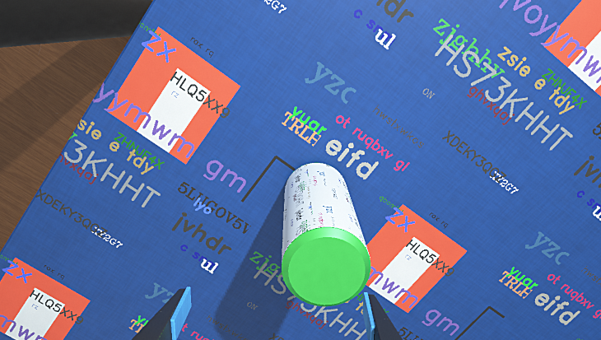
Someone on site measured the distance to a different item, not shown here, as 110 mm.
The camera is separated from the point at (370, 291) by 424 mm.
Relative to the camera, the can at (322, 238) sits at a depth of 258 mm.
